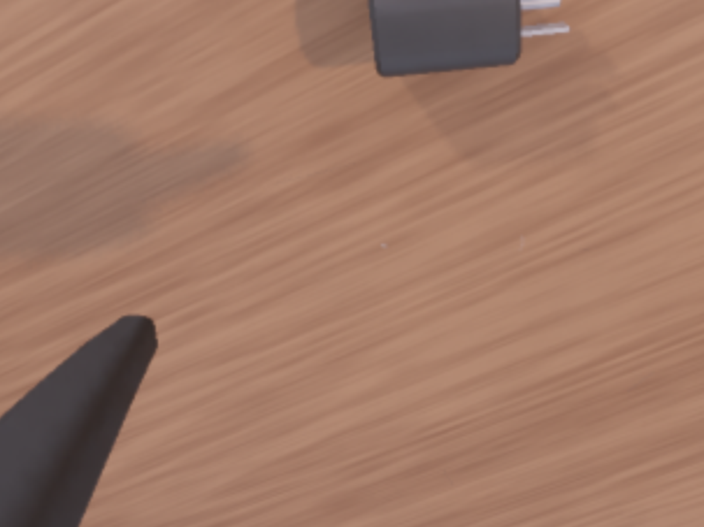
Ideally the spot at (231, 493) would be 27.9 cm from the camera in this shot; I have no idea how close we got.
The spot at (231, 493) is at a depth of 37.6 cm.
